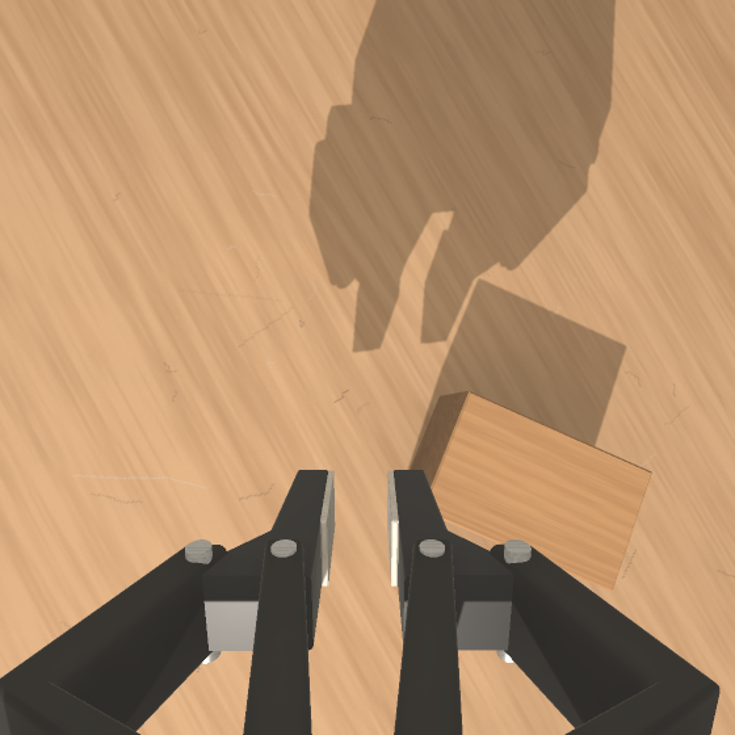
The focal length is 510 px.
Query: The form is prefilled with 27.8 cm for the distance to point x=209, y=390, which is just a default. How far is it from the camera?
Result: 17.1 cm
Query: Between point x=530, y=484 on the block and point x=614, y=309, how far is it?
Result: 8.5 cm
